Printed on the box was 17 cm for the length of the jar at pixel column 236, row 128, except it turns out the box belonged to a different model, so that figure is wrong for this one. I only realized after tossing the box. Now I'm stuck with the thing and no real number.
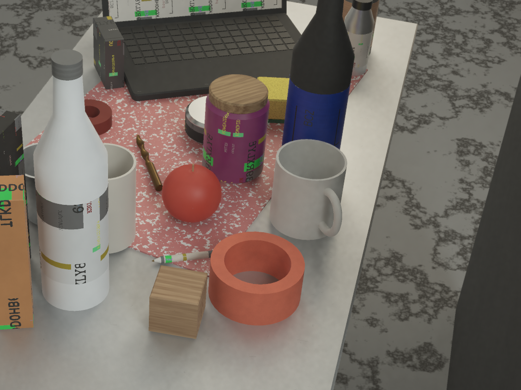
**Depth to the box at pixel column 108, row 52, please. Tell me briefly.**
Somewhere near 147 cm.

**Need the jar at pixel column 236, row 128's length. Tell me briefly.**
Probably 14 cm.

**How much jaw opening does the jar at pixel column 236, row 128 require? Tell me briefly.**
Close to 8 cm.

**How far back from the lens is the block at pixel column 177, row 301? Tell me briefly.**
About 110 cm from the camera.

